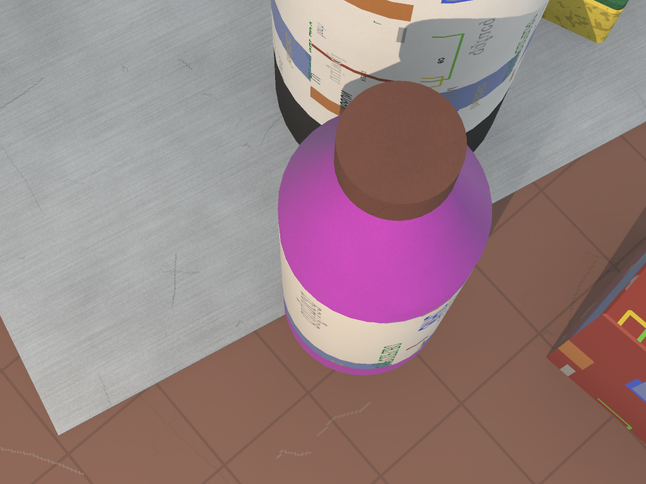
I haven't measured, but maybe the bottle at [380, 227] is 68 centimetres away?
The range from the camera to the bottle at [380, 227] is 26.6 centimetres.
